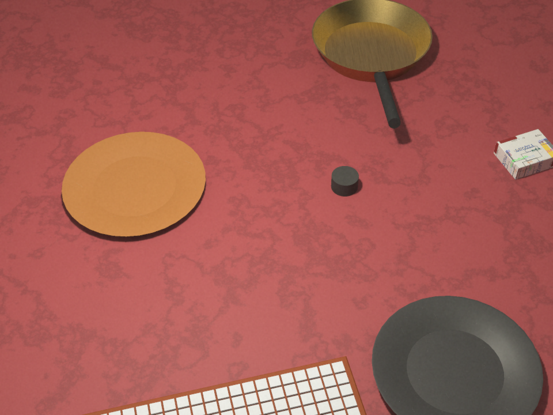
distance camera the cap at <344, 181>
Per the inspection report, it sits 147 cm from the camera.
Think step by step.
Depth ≈ 147.0 cm (your figure)
There's nothing to calculate: the depth is 147.0 cm.
